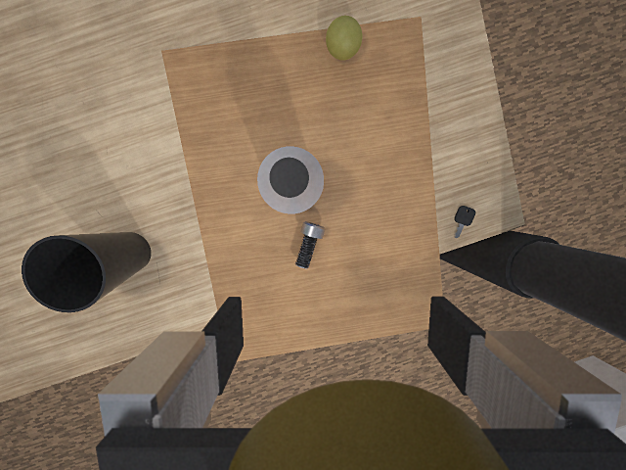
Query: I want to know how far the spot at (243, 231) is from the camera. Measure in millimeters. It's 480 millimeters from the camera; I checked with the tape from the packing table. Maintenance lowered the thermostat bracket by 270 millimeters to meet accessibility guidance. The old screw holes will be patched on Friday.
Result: 480 millimeters
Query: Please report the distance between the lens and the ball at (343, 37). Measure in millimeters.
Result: around 394 millimeters
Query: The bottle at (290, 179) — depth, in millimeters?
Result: around 268 millimeters
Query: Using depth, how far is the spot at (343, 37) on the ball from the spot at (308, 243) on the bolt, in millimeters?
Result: around 310 millimeters
